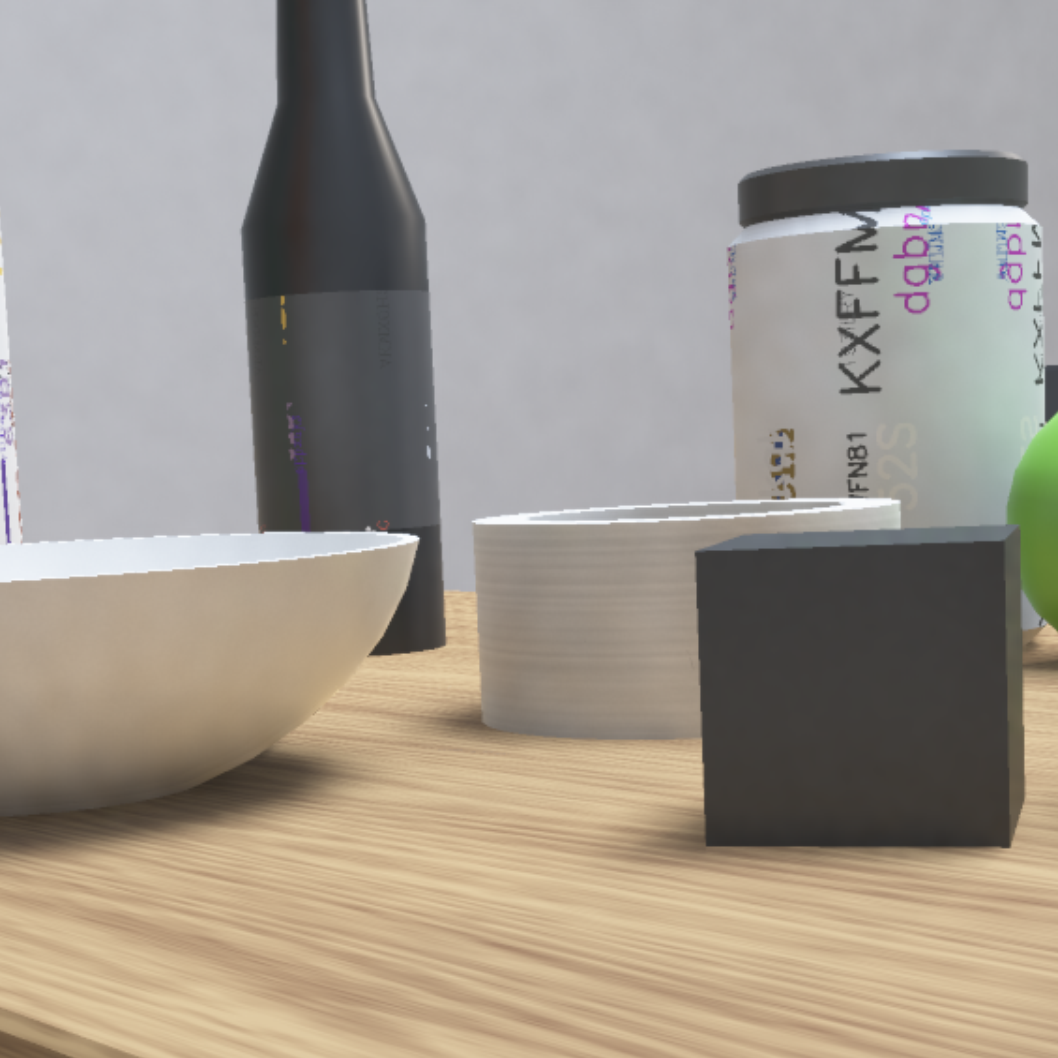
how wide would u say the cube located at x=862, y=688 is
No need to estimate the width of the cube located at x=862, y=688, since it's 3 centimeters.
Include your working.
True span ≈ 3.0 cm (your figure)
No estimate is needed, so the answer is 3.0 cm.
